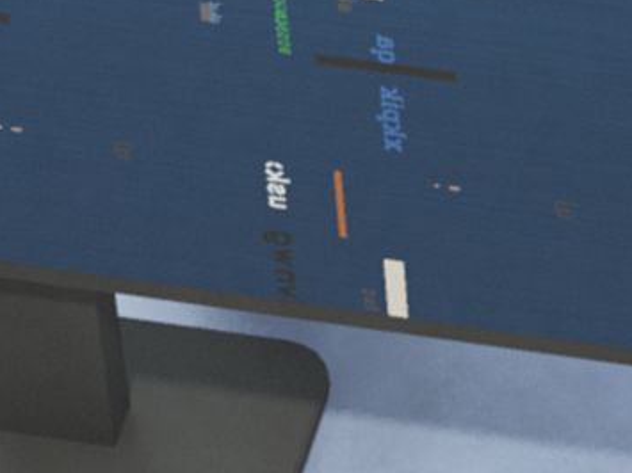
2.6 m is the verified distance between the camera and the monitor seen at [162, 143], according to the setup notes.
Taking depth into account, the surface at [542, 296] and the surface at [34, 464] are 0.3 m apart.
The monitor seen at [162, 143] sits 2.6 m from the camera.
